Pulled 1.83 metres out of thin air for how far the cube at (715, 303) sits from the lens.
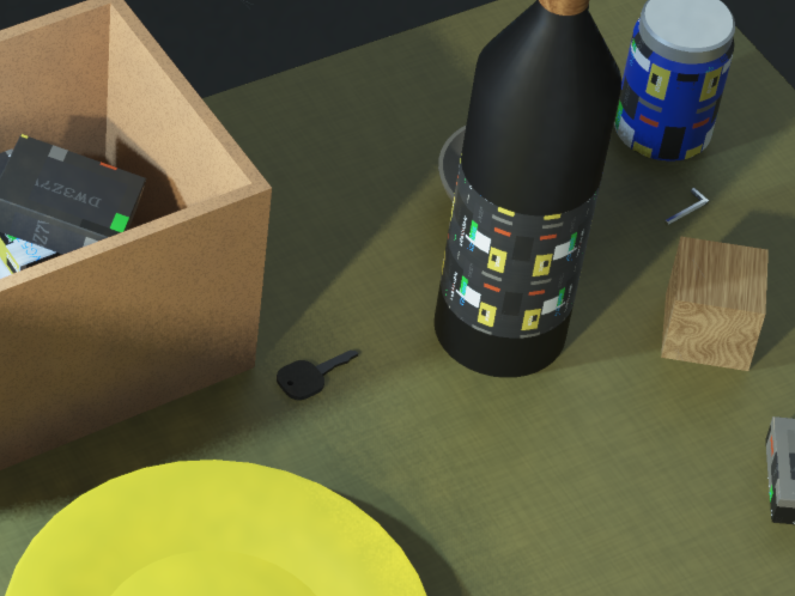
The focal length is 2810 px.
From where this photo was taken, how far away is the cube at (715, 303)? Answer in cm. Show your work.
Actual size ≈ 6.3 cm
Endpoints: (665, 296), (763, 311)
Size in pixels = √((763 - 665)² + (311 - 296)²) = 99 px
Depth = focal length × actual size / size in pixels = 2810 × 6.3 / 99 = 178.8 cm
